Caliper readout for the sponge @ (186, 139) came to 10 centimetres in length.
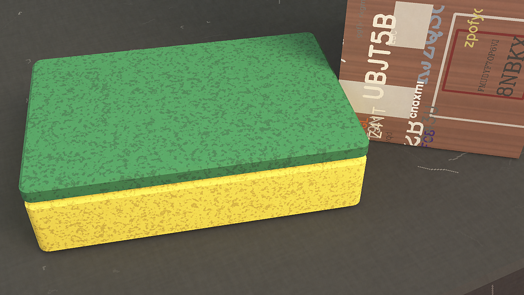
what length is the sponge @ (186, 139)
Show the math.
True span ≈ 10.0 cm (given)
Answer: 10.0 cm
